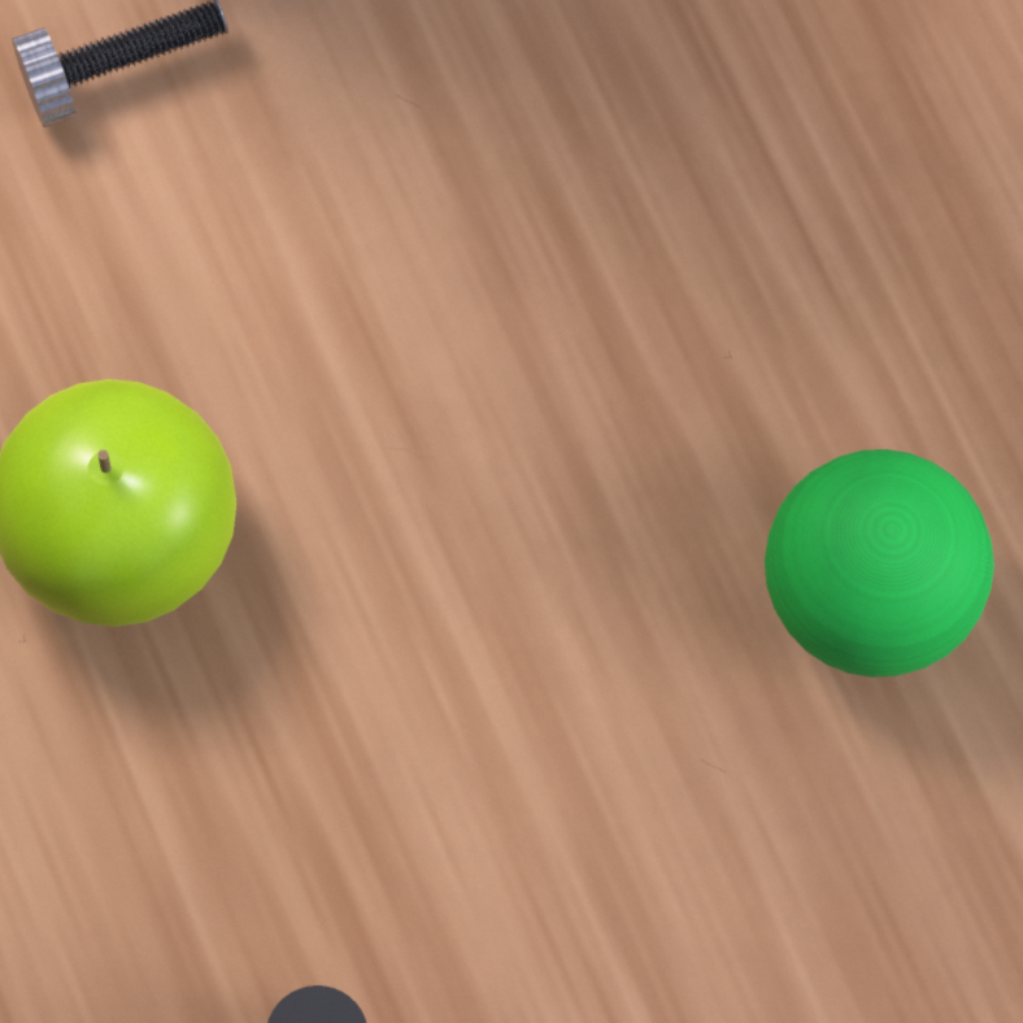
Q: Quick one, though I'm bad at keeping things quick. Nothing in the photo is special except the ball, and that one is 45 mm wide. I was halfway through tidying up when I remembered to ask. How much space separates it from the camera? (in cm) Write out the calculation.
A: Physical size = 4.5 cm, as given
Opposite edges: (772, 598), (986, 527)
Size in the image = √((986 − 772)² + (598 − 527)²) = 225 px
Focal length ≈ 4190 px
Depth = focal length × physical size ÷ size in the image = 4190 × 4.5 ÷ 225 = 83.8 cm
